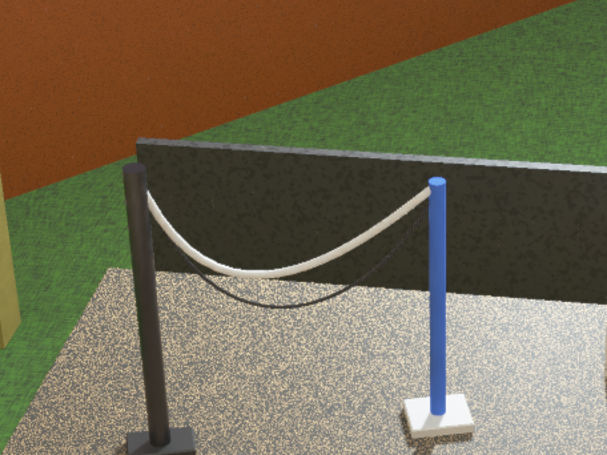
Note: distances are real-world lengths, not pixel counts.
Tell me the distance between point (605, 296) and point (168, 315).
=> About 0.7 m, straight-line.
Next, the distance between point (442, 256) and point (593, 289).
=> Roughly 0.7 m.
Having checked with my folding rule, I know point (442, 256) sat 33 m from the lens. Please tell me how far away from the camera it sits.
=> That 33 m doesn't fit this picture. I'd estimate 2.3 m.
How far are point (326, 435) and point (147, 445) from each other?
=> I get 0.2 m.
